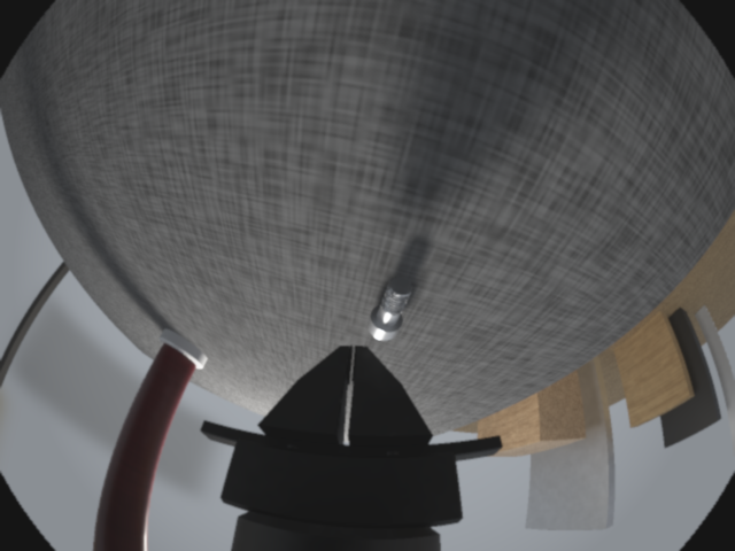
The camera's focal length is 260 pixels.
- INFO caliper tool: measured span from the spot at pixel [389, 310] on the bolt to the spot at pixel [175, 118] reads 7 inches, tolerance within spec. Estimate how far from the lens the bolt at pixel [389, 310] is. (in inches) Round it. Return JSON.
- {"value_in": 6}
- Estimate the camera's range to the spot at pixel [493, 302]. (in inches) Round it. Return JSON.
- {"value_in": 6}
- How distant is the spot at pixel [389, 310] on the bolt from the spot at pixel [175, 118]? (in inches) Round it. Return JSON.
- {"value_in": 7}
